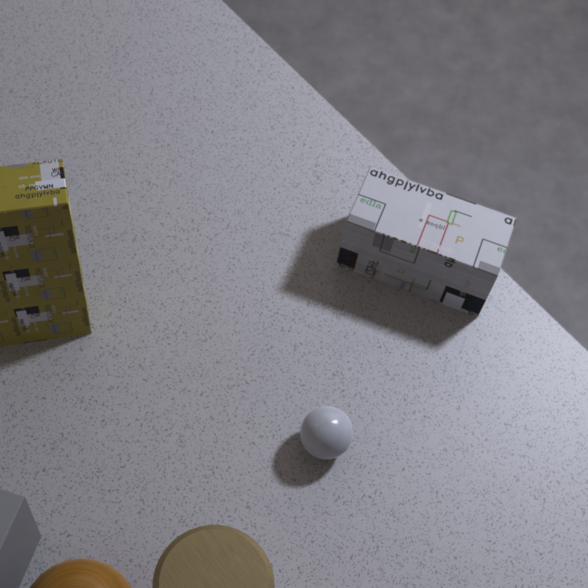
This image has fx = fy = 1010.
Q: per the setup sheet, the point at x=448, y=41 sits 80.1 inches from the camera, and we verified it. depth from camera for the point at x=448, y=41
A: 80.1 inches
